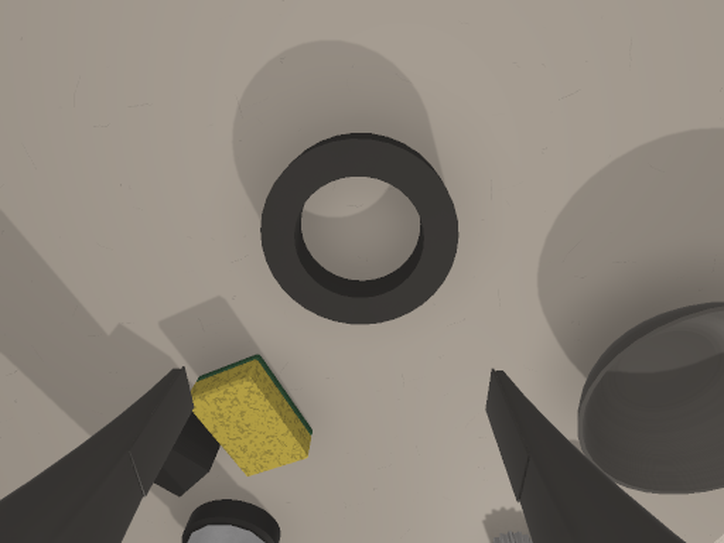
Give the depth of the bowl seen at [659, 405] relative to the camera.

31 cm

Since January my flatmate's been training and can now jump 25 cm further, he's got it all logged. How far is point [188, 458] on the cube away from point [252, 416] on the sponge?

6 cm

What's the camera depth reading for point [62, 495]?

8 cm

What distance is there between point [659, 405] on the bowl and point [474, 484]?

16 cm

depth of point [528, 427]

10 cm

